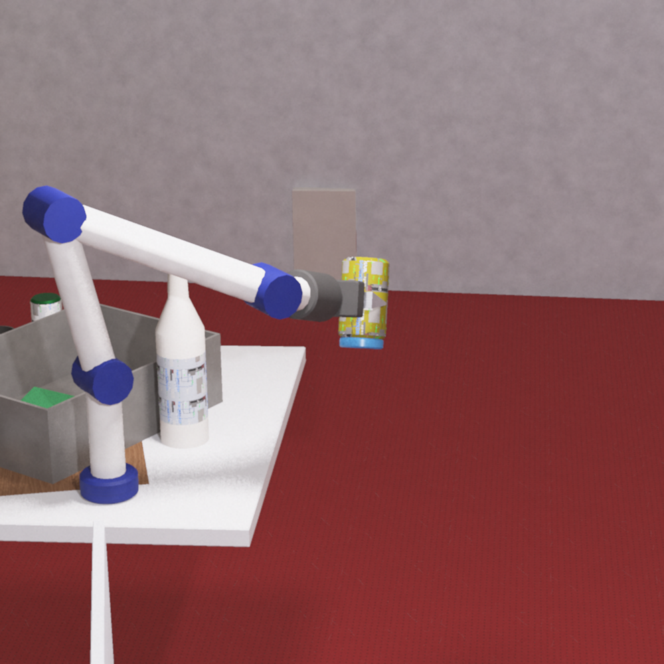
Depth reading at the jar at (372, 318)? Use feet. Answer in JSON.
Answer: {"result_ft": 10.2}
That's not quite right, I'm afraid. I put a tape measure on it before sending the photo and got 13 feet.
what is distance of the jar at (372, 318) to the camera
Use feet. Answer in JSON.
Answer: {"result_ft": 13}
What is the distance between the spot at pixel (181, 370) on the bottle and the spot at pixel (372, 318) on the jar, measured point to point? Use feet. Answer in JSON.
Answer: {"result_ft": 1.3}
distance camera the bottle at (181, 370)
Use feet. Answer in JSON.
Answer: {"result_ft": 12.9}
